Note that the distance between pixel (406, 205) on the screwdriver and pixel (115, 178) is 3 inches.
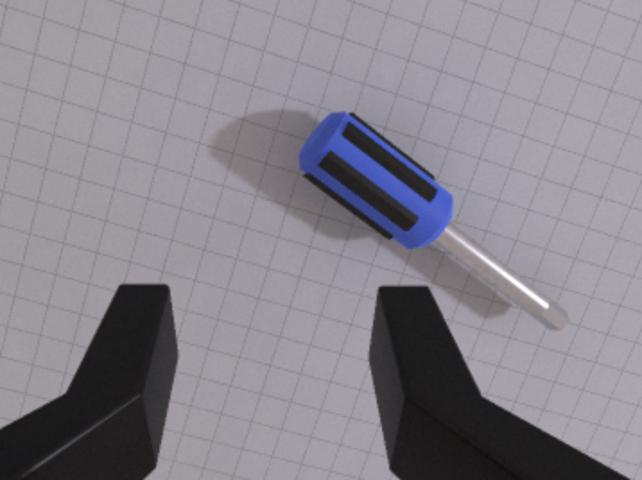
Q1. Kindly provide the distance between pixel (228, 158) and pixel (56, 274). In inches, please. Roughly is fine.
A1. Approx. 2 inches

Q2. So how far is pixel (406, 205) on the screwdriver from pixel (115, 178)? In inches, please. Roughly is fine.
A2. 3 inches

